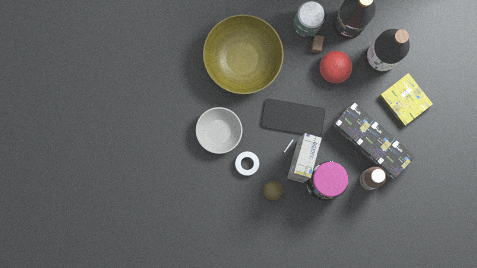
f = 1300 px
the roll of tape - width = 0.06 meters
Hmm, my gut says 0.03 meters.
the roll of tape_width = 0.06 meters
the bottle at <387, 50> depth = 2.94 meters
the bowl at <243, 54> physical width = 0.19 meters
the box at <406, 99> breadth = 0.09 meters
